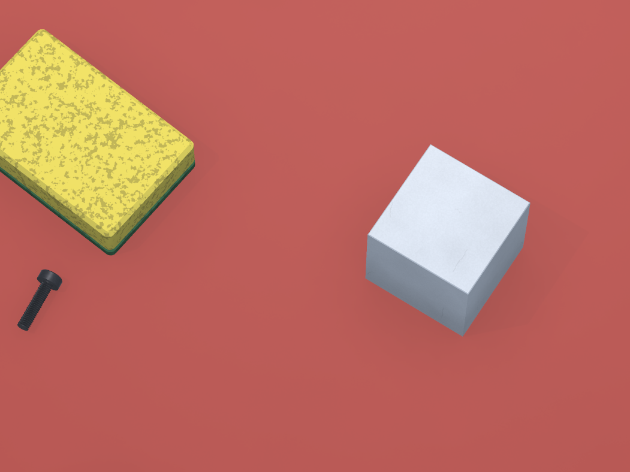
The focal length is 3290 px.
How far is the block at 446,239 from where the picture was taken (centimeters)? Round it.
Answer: 151
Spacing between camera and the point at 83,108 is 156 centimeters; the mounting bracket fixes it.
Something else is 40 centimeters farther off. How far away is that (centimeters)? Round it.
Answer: 196
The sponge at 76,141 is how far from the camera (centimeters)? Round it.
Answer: 155
